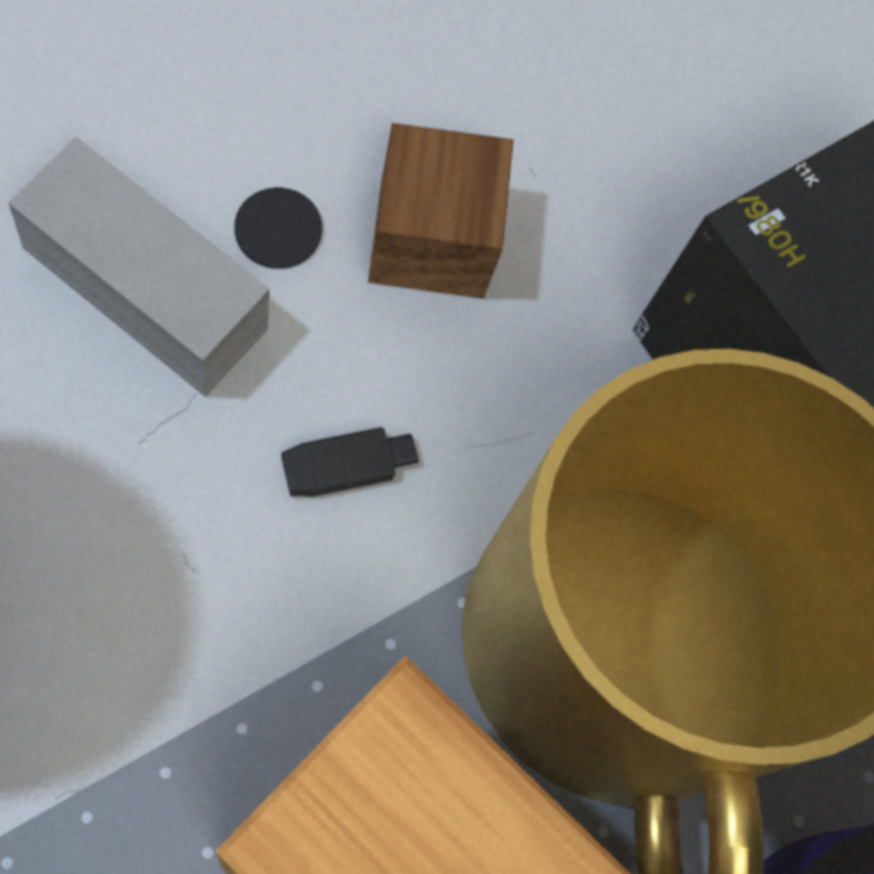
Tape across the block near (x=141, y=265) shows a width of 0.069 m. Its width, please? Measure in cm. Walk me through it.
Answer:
Real size = 6.9 cm (as stated)
Answer: 6.9 cm
